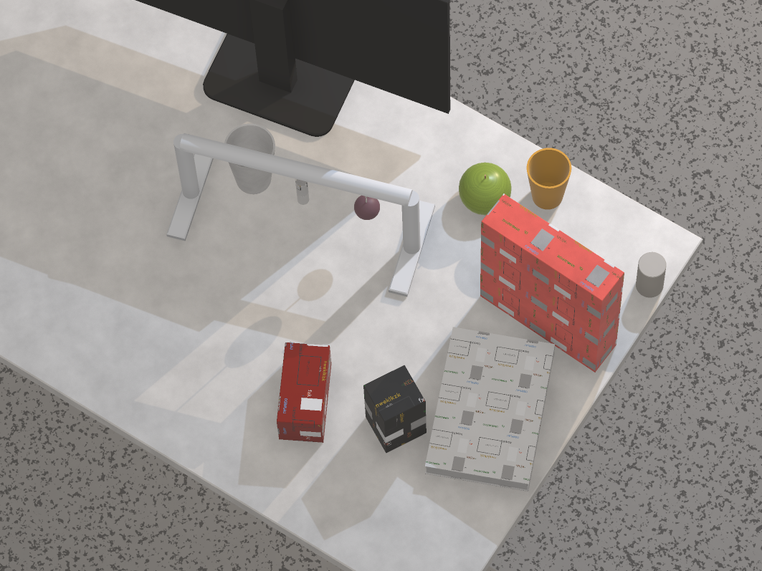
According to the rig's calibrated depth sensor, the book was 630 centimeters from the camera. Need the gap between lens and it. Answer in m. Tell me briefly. 6.3m, as you mentioned.
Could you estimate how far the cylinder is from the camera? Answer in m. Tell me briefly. The camera is 6.35m from the cylinder.
